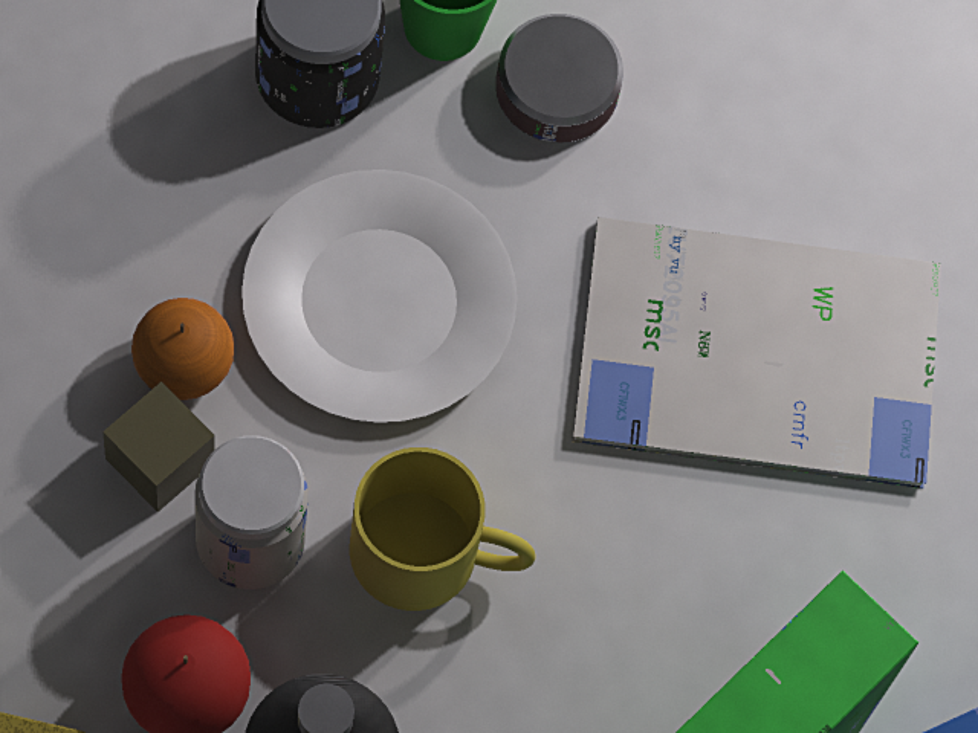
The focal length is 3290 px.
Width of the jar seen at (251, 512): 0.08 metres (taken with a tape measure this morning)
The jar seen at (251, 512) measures 0.08 metres across.
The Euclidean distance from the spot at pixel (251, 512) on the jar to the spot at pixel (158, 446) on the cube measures 0.12 metres.
